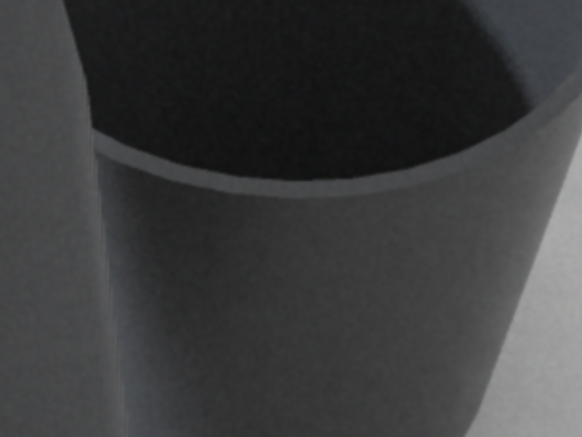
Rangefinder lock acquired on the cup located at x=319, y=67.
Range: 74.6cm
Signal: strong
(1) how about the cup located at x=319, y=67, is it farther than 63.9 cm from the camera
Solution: yep
